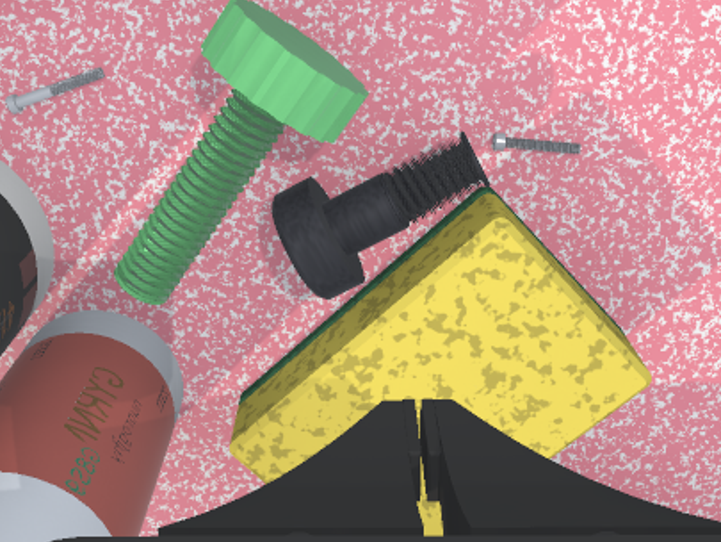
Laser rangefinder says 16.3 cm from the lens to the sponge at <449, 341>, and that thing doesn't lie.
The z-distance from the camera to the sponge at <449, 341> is 16.3 cm.
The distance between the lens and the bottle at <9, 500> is 12.5 cm.
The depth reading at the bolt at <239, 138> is 15.2 cm.
